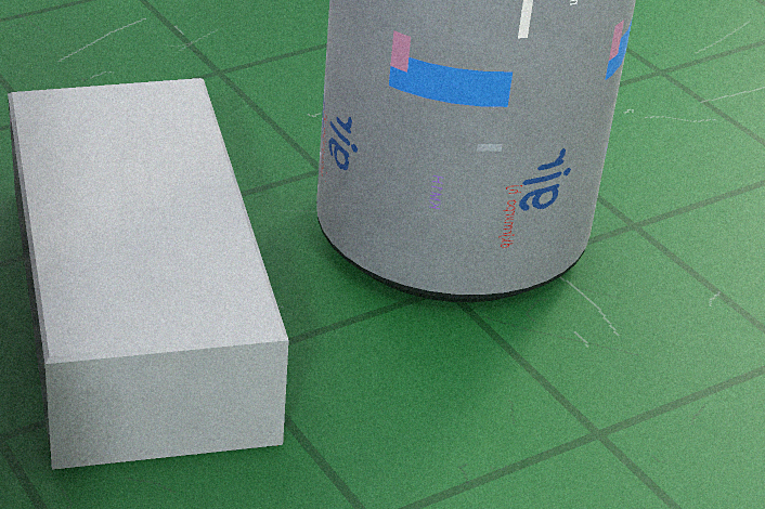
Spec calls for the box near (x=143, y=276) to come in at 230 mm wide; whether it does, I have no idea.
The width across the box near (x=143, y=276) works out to 39 mm.
